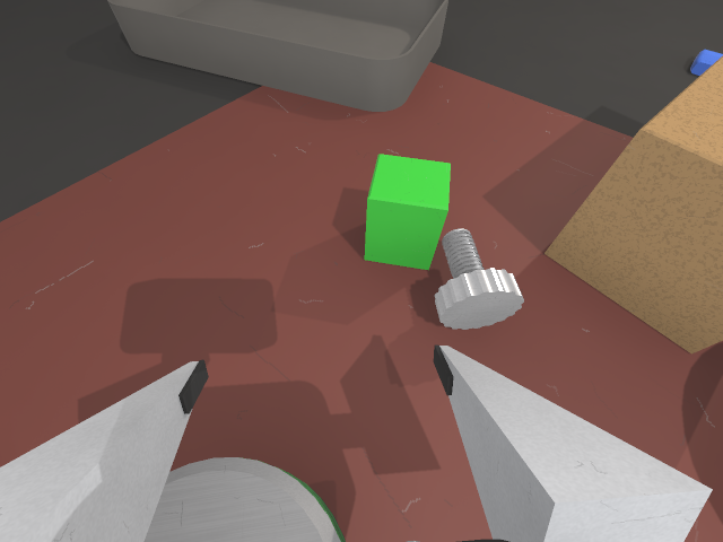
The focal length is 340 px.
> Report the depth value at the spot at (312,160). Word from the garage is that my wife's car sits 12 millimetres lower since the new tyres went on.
245 millimetres
